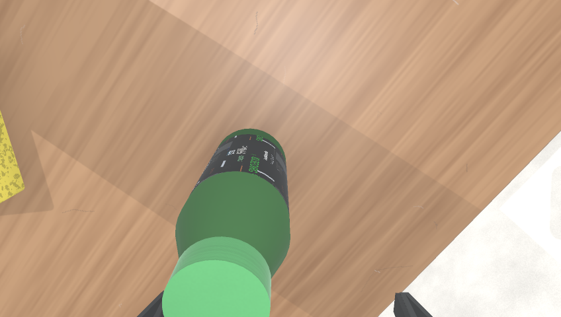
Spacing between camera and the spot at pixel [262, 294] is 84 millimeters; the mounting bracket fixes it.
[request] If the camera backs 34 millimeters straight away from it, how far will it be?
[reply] It works out to 118 millimeters.
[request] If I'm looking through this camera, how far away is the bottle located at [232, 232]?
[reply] 95 millimeters from the camera.
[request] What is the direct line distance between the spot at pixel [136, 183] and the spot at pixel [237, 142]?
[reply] I get 64 millimeters.
